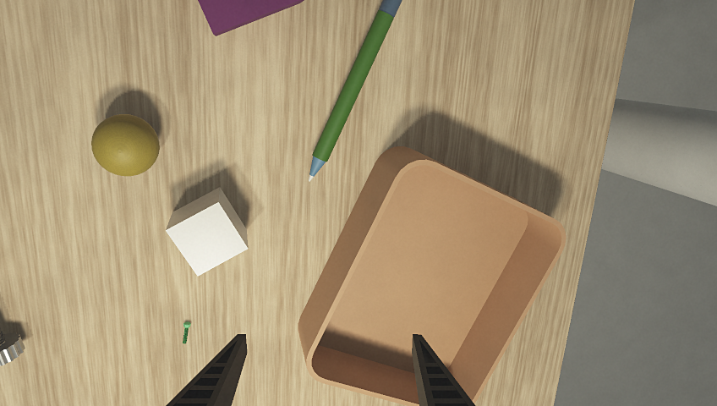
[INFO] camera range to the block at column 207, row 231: 0.327 meters
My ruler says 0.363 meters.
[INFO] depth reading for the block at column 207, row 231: 0.363 meters
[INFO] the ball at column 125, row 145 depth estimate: 0.332 meters
